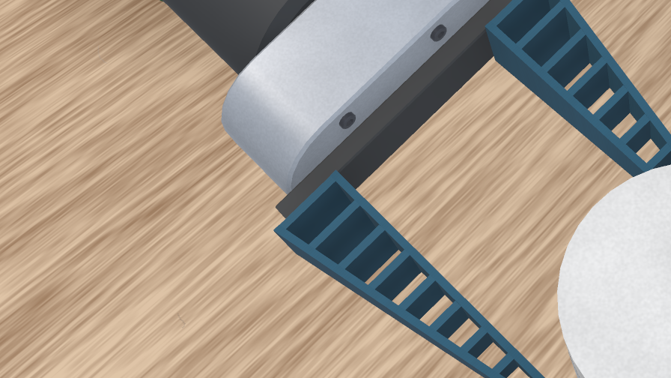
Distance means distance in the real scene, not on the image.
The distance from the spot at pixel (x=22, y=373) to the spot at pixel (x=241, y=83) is 15.8 cm.
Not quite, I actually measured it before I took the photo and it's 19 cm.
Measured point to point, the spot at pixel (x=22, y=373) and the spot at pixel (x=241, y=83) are 19 cm apart.
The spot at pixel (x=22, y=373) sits 55.8 cm from the camera.
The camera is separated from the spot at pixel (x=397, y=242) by 42.5 cm.
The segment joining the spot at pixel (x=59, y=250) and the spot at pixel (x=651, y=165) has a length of 29.6 cm.
